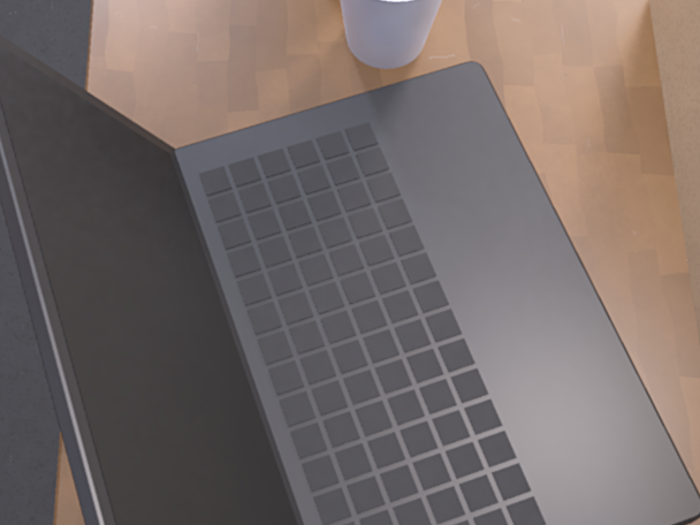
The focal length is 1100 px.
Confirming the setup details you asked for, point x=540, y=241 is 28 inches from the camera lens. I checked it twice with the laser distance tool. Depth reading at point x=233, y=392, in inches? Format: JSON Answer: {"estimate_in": 24.6}
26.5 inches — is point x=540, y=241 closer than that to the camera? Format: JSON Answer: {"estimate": false}
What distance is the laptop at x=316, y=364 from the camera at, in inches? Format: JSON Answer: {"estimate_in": 26.3}
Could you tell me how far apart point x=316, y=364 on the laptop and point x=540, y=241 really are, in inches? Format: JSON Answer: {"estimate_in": 6.6}
